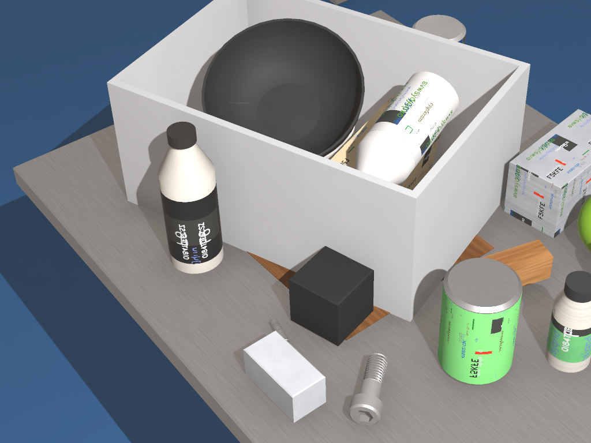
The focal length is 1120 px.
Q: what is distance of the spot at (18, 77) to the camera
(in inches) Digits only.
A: 104.4
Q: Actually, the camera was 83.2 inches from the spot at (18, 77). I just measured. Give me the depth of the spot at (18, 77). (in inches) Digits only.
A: 83.2
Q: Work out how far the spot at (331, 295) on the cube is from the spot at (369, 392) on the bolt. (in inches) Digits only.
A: 3.3
